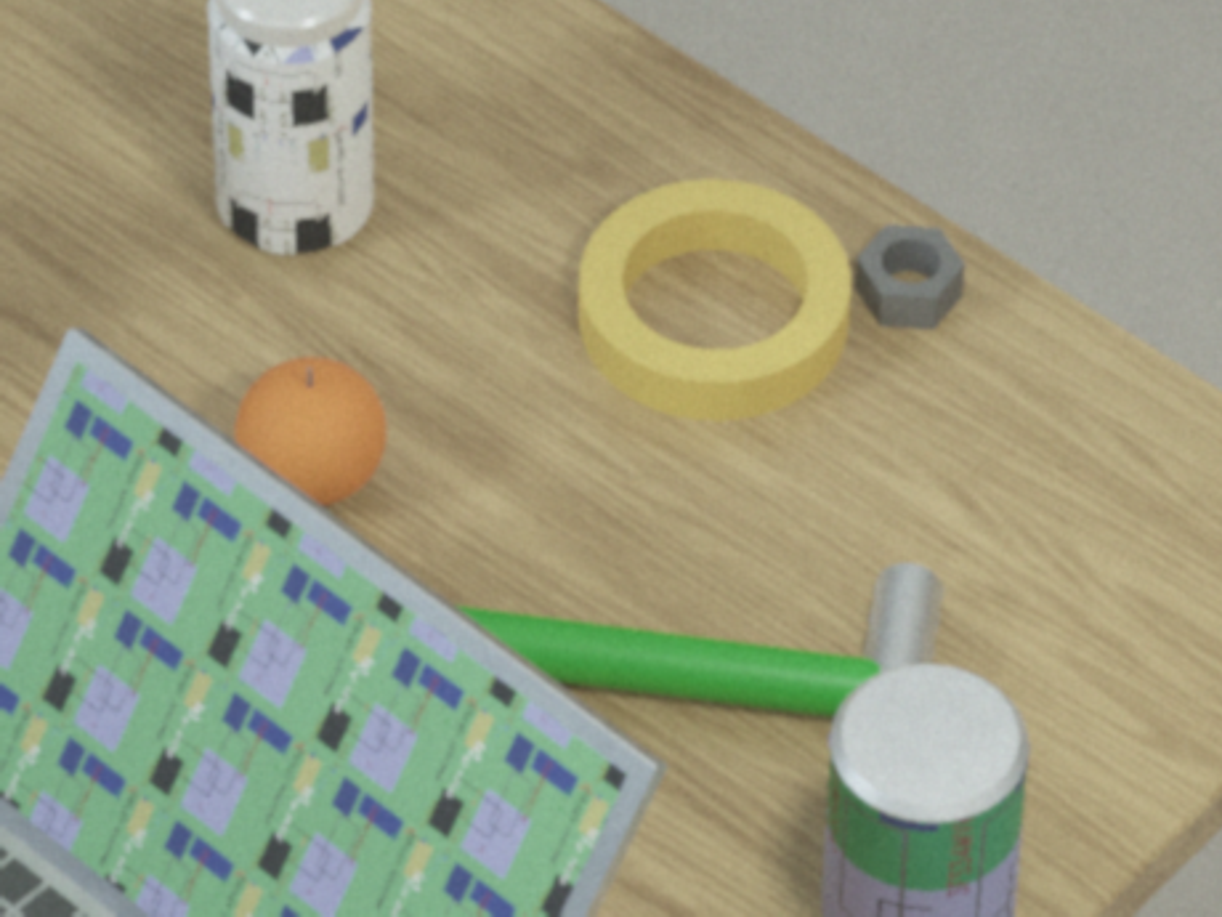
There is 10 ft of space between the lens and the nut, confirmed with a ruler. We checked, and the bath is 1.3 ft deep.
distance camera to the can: 9.1 ft
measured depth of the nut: 10 ft
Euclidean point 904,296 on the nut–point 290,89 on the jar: 0.9 ft
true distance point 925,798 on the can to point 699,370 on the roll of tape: 1 ft
